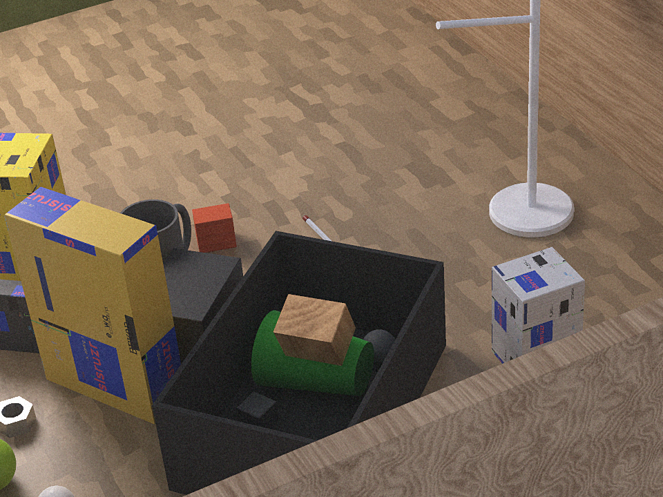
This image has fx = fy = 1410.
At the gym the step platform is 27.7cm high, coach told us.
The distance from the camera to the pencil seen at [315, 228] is 178.8cm.
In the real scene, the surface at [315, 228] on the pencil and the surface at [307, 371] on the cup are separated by 32.9cm, point to point.
